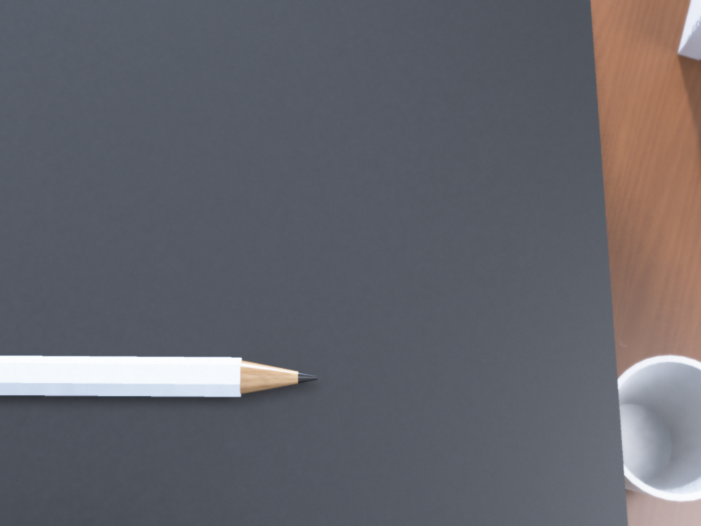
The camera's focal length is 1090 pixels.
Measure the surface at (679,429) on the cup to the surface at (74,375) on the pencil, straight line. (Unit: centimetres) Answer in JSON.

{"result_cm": 45.8}

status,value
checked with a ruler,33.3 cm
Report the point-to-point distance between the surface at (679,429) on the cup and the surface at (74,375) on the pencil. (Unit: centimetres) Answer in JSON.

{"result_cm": 33.3}

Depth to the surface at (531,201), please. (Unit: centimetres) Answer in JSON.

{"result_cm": 16.7}

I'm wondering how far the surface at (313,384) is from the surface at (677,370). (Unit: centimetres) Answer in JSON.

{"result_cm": 27.7}

